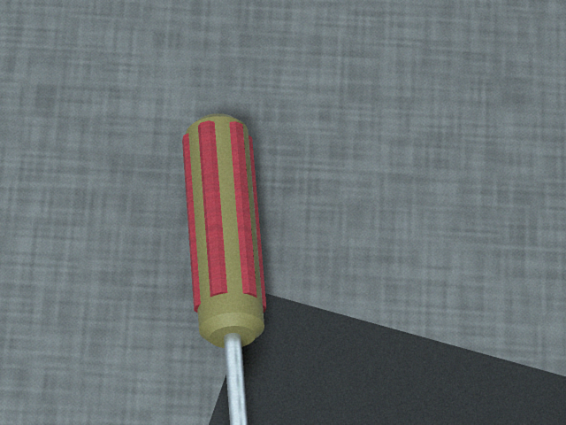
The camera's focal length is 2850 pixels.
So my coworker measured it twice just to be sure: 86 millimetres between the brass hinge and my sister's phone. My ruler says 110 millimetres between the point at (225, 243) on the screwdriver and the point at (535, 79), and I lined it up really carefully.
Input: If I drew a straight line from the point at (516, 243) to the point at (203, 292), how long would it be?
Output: 89 millimetres.
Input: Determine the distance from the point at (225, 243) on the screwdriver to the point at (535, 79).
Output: 110 millimetres.
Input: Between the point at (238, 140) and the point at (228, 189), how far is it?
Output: 16 millimetres.
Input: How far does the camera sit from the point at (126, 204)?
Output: 765 millimetres.
